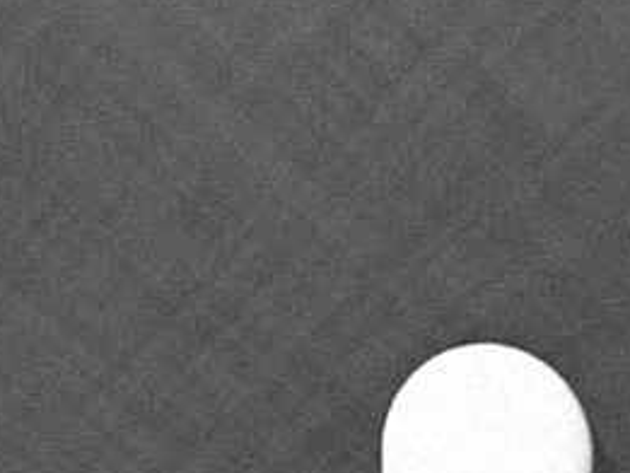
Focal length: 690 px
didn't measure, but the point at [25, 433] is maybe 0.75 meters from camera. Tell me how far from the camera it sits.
0.12 meters
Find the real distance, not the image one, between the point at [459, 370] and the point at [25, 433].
0.08 meters
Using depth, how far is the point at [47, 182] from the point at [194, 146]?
0.02 meters
